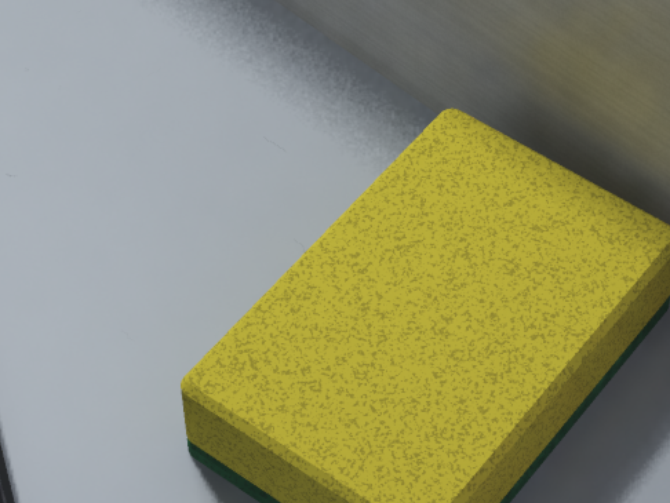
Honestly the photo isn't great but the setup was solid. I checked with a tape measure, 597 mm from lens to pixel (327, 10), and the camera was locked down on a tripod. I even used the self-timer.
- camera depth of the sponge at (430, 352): 497 mm
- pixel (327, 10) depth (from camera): 597 mm
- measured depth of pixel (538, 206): 525 mm
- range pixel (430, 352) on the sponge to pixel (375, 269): 29 mm
